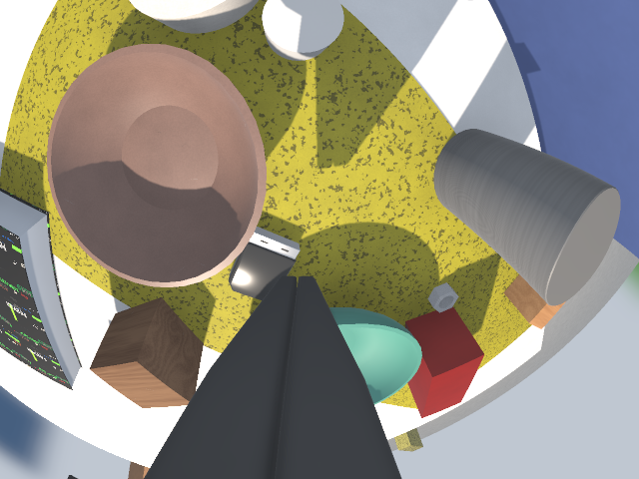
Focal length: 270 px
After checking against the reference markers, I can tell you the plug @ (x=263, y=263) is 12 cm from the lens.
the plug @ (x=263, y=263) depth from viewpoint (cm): 12
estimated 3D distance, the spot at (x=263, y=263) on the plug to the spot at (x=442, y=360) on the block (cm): 11.9
